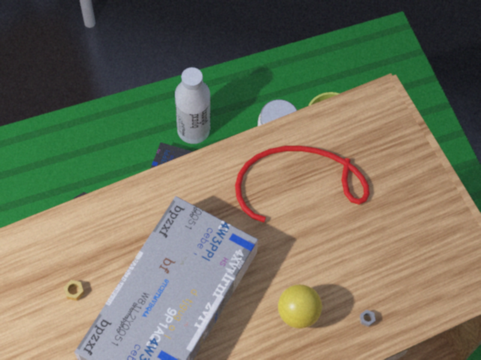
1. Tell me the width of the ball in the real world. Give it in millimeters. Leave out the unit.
38
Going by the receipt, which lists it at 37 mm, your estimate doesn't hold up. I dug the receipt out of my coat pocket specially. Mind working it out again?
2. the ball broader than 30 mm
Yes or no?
Yes.
